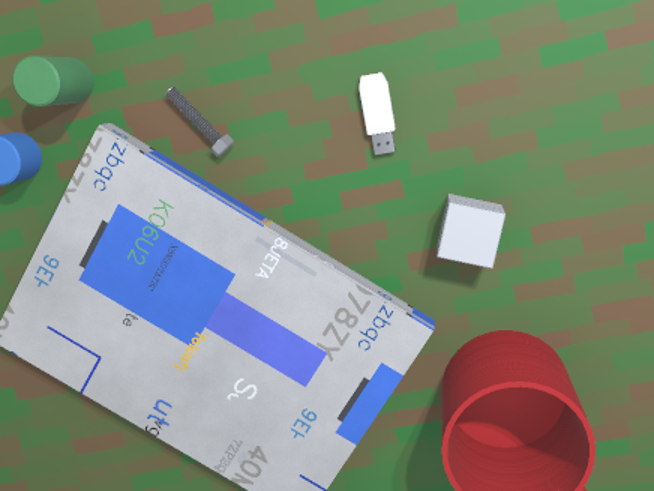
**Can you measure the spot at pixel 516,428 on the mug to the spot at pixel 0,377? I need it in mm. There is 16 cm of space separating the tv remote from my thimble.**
339 millimetres

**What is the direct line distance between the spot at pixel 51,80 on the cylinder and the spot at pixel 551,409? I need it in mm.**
347 millimetres

